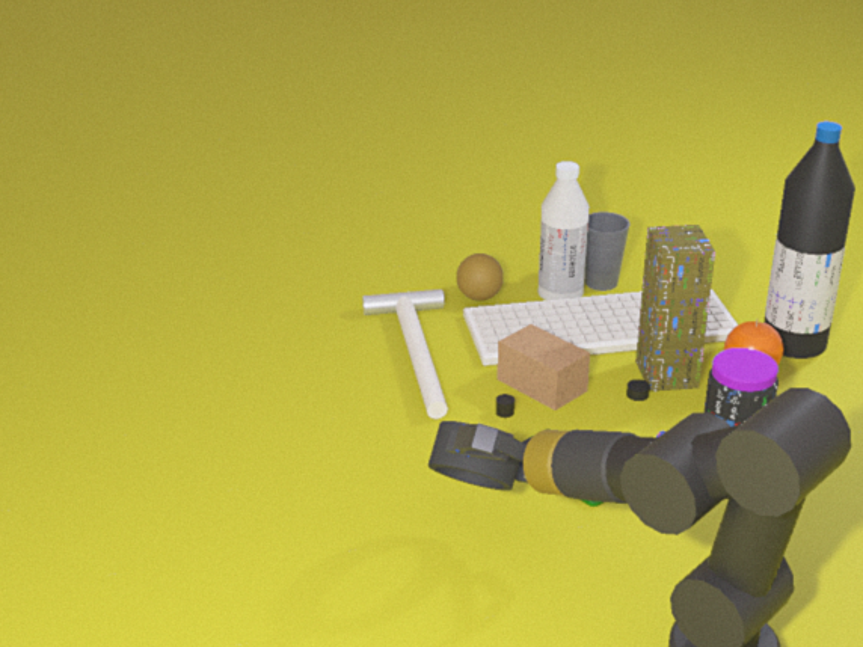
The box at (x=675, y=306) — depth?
1.68m
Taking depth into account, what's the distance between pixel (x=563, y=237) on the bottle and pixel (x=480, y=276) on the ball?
0.13m
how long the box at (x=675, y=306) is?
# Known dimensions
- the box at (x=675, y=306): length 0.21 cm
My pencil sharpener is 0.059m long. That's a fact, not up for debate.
I think there's been a mix-up: it looks like 0.21m, not 0.21 cm.
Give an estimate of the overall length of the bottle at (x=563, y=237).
0.2m
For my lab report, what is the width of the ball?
0.06m
